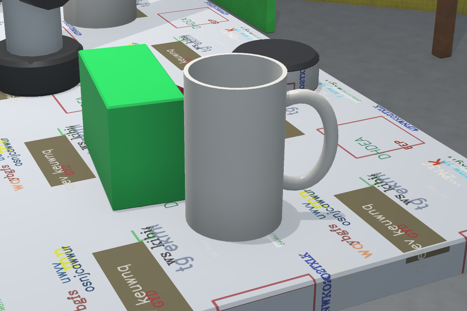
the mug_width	10.4 cm
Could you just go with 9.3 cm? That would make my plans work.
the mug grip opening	10.4 cm
